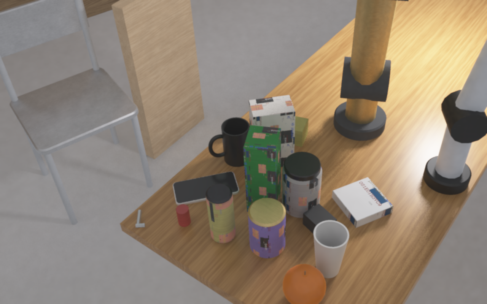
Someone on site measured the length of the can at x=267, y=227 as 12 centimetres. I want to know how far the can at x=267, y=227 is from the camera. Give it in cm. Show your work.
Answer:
Physical size ≈ 12.0 cm (from the question)
Edges: (266, 198), (266, 258)
Size in pixels = 258 - 198 = 60 px
Focal length ≈ 550 px
Depth = focal length * physical size / size in pixels = 550 * 12.0 / 60 = 110.0 cm
